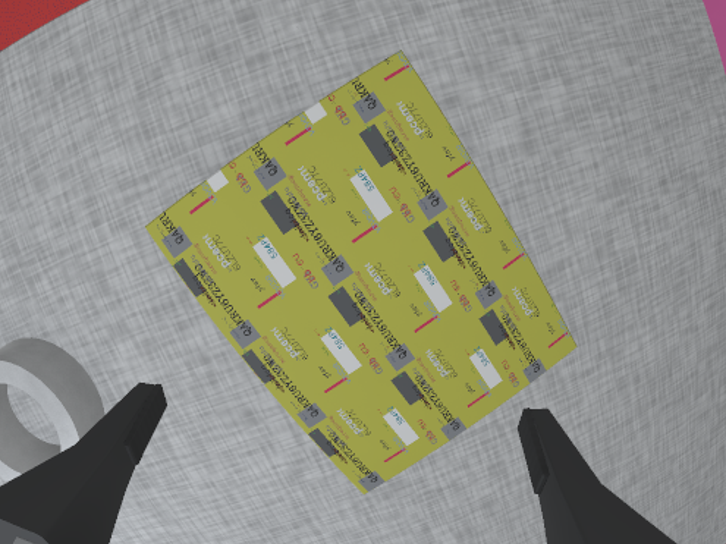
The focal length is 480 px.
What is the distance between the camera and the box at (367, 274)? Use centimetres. 24.3 centimeters.
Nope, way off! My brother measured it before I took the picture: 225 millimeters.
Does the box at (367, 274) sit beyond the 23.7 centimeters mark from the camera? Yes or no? No.
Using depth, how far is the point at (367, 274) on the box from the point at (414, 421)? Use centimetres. 8.4 centimeters.
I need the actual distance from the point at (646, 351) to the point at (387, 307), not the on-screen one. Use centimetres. 24.5 centimeters.
